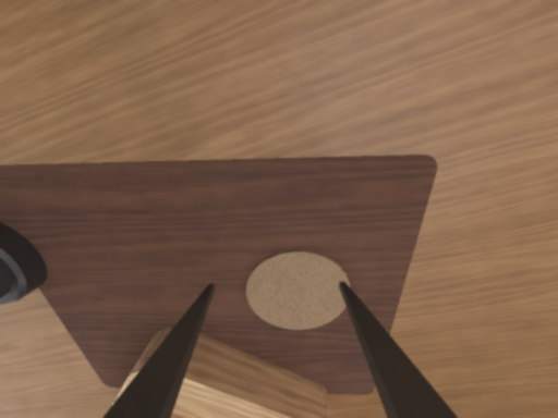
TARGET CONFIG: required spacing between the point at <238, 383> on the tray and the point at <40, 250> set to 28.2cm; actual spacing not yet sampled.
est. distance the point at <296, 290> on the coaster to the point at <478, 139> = 18.3cm
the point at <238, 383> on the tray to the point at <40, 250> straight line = 23.6cm
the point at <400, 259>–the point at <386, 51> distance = 15.9cm
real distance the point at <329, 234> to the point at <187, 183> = 12.4cm
